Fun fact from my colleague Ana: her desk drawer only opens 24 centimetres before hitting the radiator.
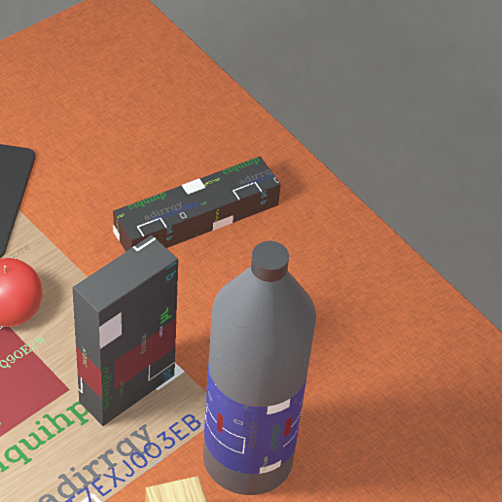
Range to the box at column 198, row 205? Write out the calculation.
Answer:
Physical size ≈ 5.6 cm
Edges: (188, 183), (206, 232)
Size in the image = √((206 - 188)² + (232 - 183)²) = 52 px
Focal length ≈ 1480 px
Distance = focal length · physical size / size in the image = 1480 · 5.6 / 52 = 159.4 cm
